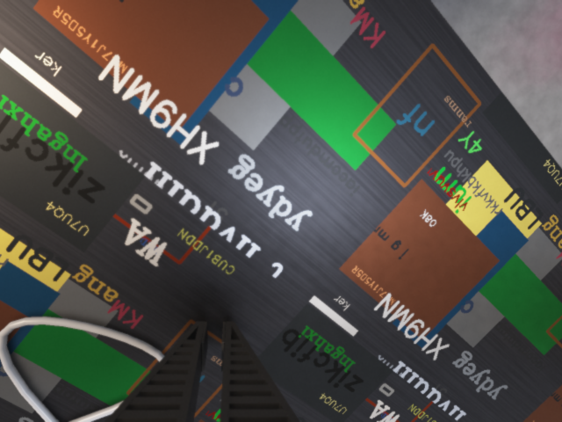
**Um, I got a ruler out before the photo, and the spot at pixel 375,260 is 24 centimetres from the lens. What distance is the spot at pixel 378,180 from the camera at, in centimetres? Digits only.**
22.6

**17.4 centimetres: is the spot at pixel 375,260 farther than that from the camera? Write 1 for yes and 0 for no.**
1

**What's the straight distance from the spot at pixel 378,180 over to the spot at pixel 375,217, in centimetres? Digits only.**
2.9

